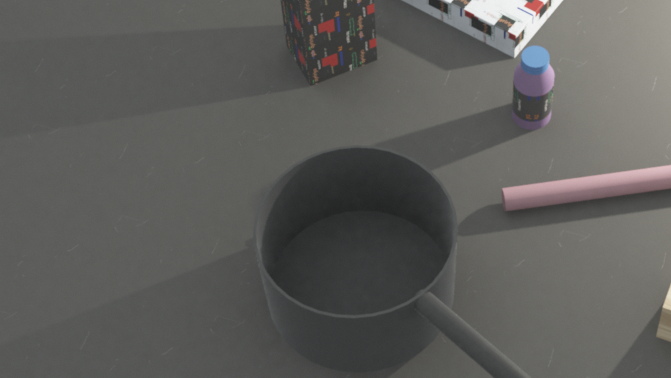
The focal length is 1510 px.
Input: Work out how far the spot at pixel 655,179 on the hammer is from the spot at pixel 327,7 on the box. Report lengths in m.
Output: about 0.4 m
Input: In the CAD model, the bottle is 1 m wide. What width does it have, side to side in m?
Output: It looks closer to 0.04 m, so I'd double-check that 1 m.
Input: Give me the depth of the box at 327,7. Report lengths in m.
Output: about 1.64 m
